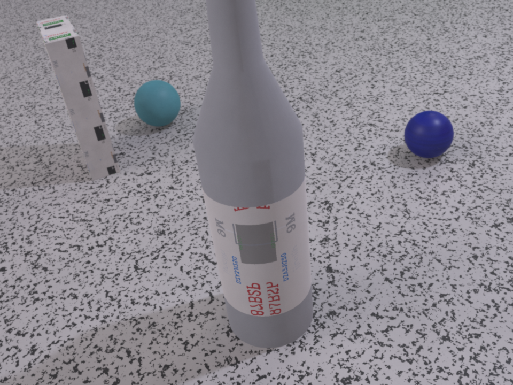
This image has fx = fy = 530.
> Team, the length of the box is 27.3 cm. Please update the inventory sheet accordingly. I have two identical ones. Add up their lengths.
54.6 cm.
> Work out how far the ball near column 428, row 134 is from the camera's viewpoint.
About 82.5 cm.
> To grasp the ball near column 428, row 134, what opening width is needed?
About 7.5 cm.
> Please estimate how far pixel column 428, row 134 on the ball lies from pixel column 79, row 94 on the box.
About 55.6 cm.
